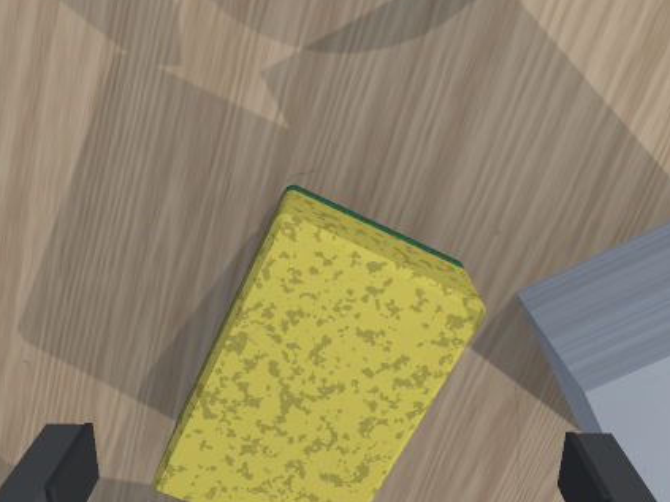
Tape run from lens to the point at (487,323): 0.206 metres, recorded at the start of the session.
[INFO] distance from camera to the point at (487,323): 0.206 metres
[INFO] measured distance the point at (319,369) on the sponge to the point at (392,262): 0.036 metres
